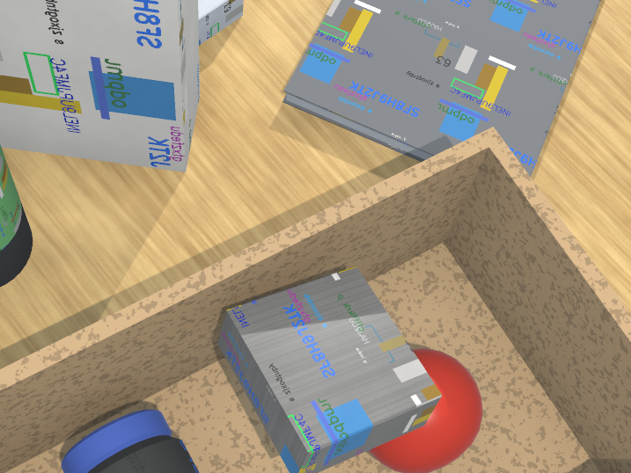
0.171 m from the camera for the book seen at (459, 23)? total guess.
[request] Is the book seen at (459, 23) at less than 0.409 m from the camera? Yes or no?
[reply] No
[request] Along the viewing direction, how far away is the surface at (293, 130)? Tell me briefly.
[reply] 0.657 m.
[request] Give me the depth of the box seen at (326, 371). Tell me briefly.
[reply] 0.486 m, roughly.
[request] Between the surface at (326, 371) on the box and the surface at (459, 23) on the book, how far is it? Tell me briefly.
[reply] They're about 0.301 m apart.
